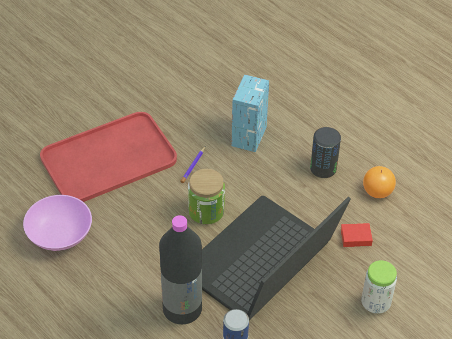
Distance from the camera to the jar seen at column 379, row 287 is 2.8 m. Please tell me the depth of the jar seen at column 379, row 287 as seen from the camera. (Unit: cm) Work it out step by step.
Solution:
Distance from the camera ≈ 280.0 cm, as given
So the depth is 280.0 cm.
